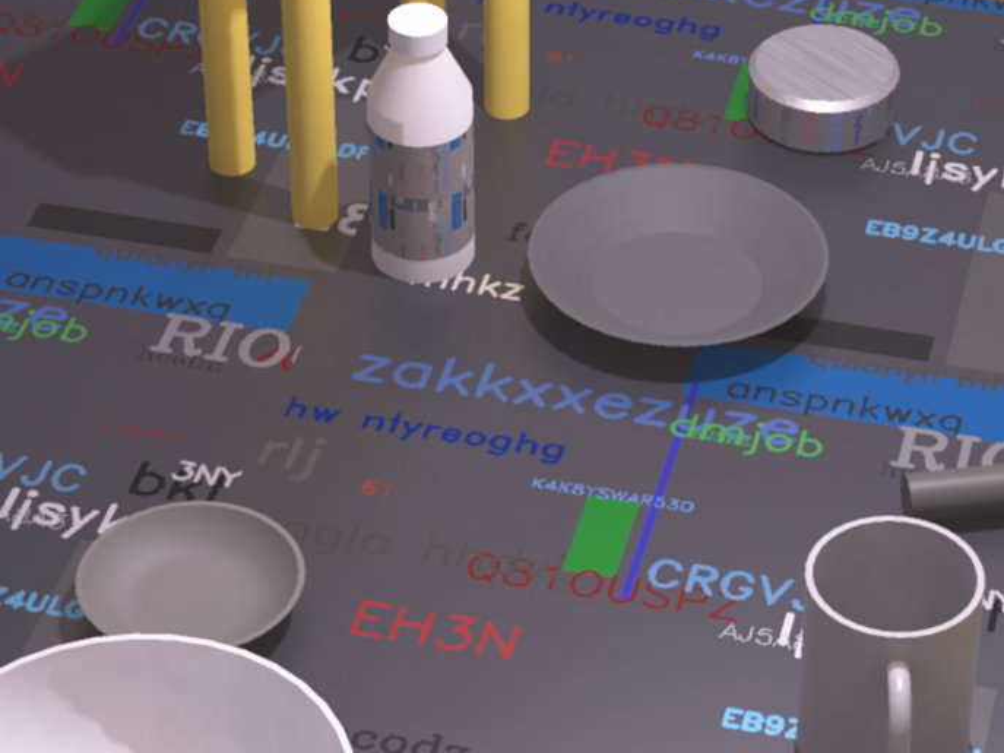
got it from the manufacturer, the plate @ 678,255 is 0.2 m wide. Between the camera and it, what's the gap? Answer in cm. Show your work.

Real size = 20.0 cm (as stated)
Edge pixels: (528, 255), (827, 255)
Size in the image = 827 − 528 = 299 px
Focal length ≈ 3720 px
Depth = focal length × real size / size in the image = 3720 × 20.0 / 299 = 248.8 cm
